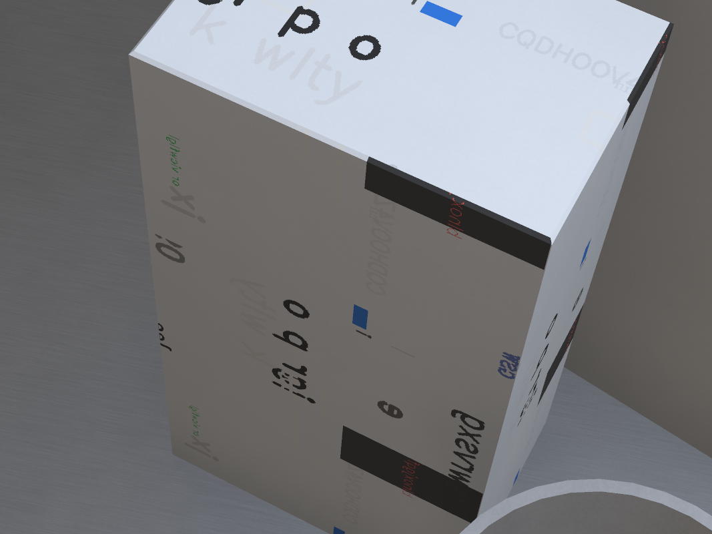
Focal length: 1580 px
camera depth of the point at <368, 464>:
406 mm
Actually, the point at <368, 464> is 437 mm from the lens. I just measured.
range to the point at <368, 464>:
437 mm
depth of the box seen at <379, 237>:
346 mm
